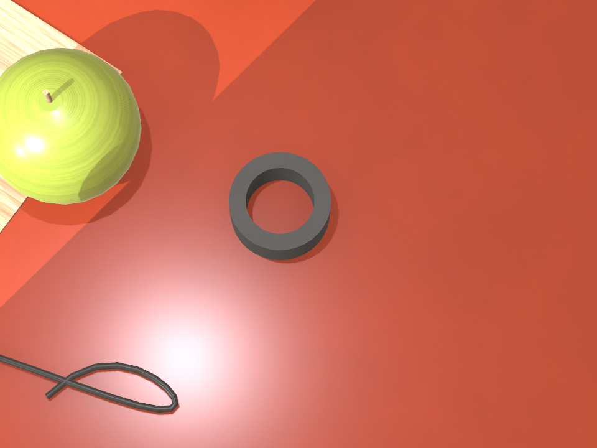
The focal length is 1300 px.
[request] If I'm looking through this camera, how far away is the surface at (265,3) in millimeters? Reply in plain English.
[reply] The range from the camera to the surface at (265,3) is 654 millimetres.
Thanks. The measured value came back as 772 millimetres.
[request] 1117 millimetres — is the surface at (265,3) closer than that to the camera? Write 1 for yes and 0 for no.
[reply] 1
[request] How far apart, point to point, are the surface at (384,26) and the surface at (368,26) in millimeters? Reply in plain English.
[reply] Measured point to point, the surface at (384,26) and the surface at (368,26) are 9 millimetres apart.
